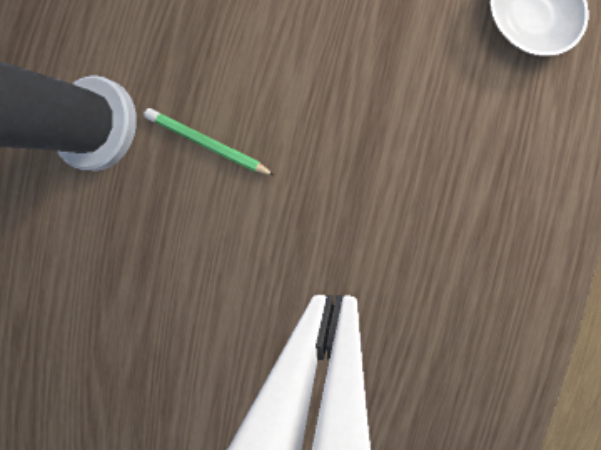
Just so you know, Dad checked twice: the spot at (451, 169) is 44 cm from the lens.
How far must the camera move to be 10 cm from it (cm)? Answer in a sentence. It works out to 34 cm.
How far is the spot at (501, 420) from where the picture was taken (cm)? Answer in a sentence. Seen from the camera, the spot at (501, 420) lies at a depth of 44.9 cm.
